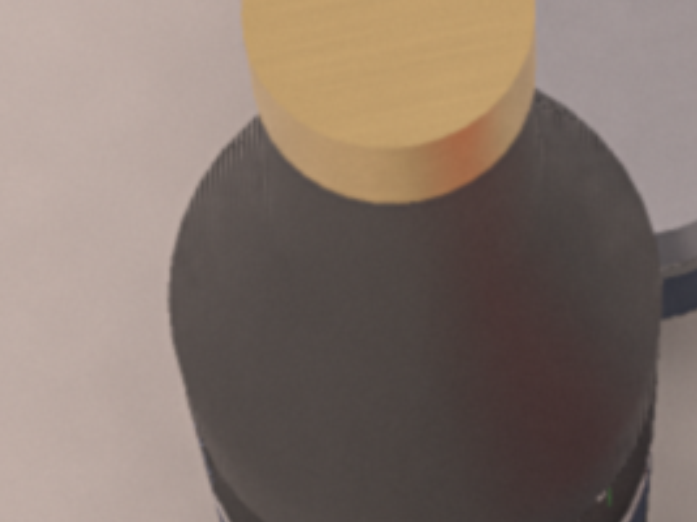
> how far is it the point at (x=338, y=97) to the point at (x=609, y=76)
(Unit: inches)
8.4 inches
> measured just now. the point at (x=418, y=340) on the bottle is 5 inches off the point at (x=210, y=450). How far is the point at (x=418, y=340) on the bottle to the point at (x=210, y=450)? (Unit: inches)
5 inches
